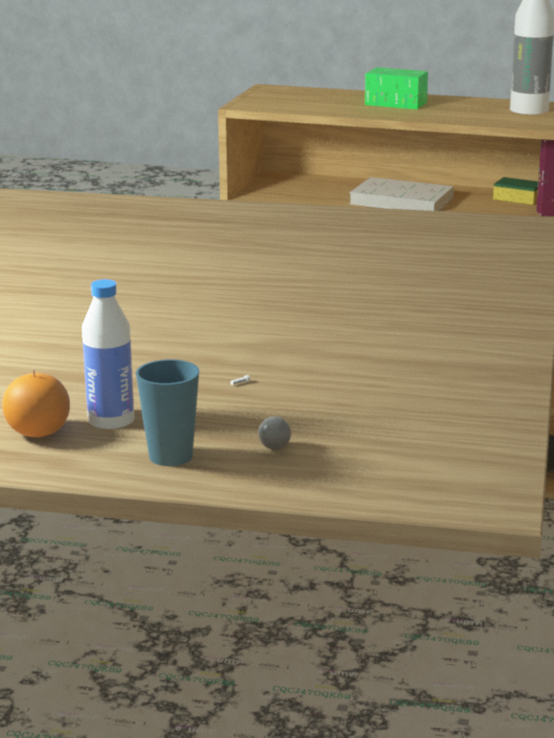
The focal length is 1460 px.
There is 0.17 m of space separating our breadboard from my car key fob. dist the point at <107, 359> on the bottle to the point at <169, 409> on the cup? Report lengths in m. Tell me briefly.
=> Estimated: 0.14 m.
